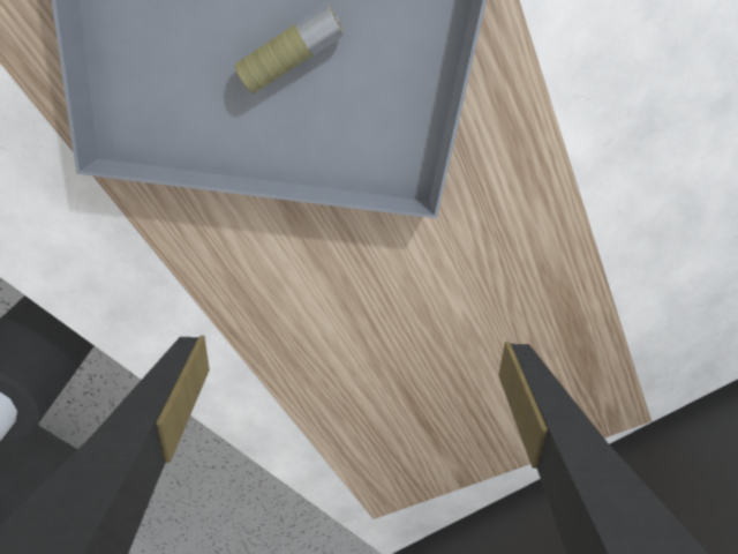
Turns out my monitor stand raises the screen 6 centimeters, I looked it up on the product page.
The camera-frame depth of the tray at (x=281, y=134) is 35.6 centimeters.
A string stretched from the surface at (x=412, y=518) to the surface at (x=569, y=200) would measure 40.2 centimeters.
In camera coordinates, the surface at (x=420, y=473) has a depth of 54.1 centimeters.
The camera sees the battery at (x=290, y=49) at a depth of 31 centimeters.
